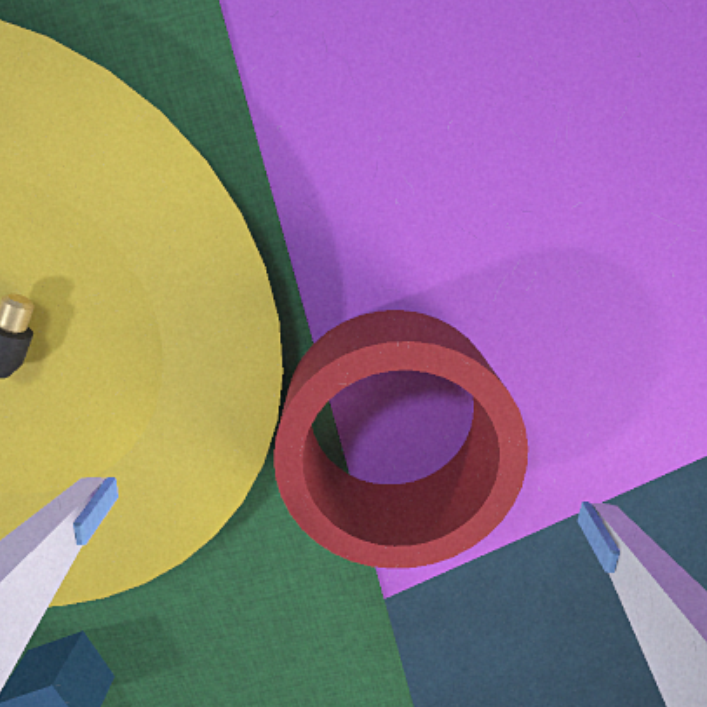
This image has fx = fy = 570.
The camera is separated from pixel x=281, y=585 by 295 mm.
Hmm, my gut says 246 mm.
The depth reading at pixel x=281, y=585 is 295 mm.
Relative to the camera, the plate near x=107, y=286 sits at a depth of 242 mm.
